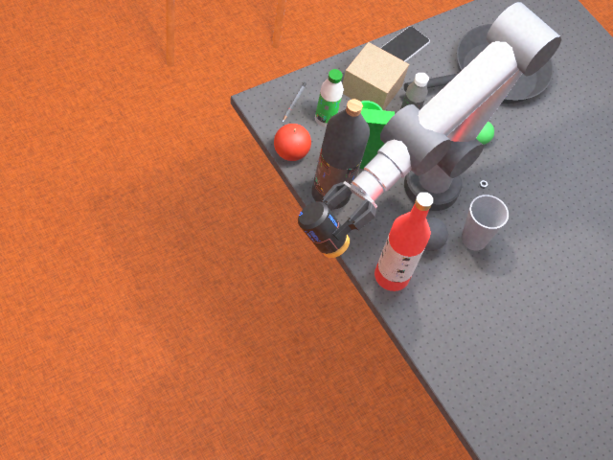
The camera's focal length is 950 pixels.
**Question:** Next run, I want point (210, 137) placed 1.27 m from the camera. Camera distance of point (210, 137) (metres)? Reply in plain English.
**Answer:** About 3.1 m.

